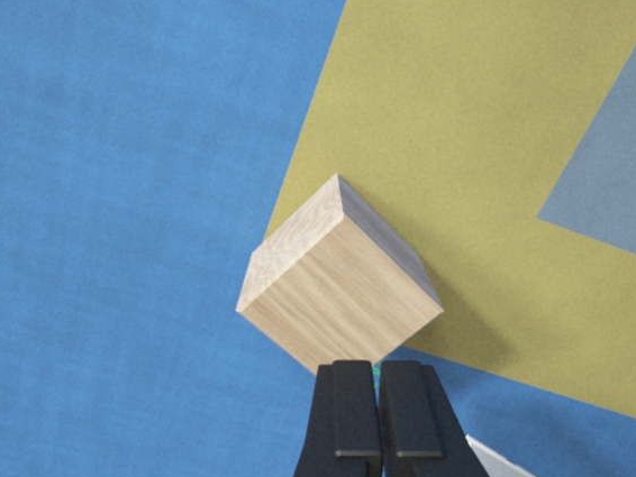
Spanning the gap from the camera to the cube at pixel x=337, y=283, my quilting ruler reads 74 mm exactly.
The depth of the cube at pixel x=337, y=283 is 74 mm.
